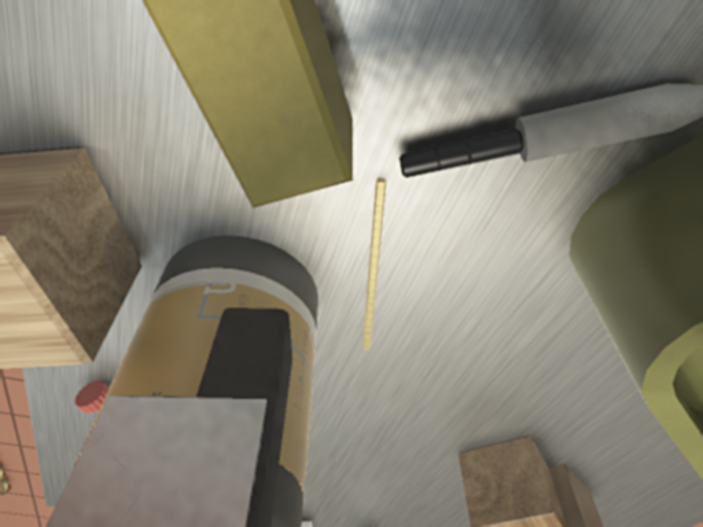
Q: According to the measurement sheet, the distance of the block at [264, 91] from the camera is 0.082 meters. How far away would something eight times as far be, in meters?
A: 0.656 meters
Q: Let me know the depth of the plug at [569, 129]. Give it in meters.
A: 0.11 meters
